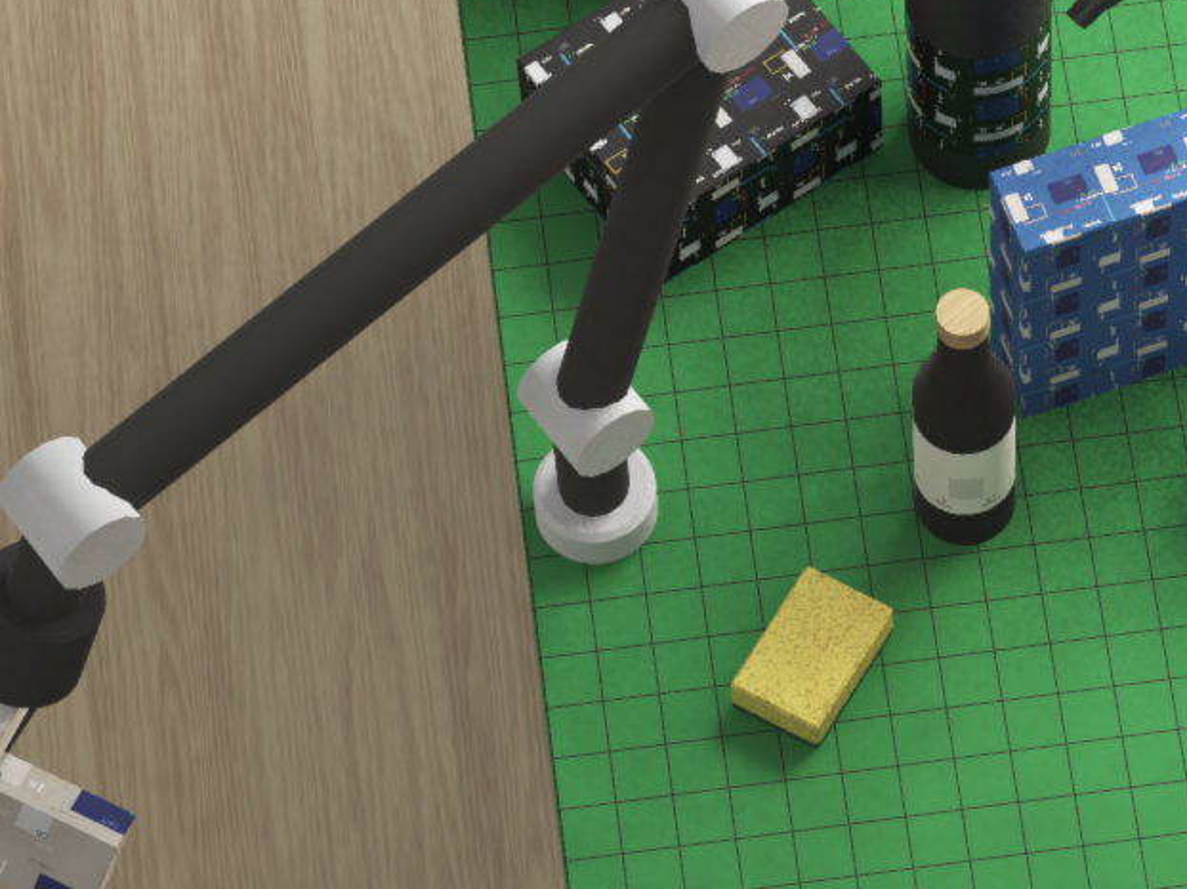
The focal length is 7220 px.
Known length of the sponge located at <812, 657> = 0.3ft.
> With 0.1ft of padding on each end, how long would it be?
That comes to 0.5ft.
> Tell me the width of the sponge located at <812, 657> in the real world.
0.2ft
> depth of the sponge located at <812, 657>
The camera is 13.2ft from the sponge located at <812, 657>.
